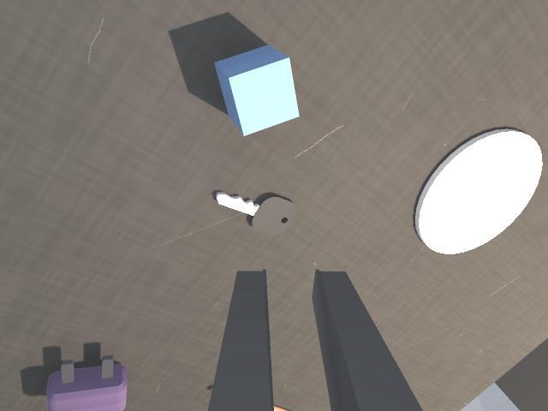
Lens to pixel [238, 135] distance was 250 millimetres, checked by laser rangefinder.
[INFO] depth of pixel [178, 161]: 245 millimetres
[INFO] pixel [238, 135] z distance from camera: 250 millimetres
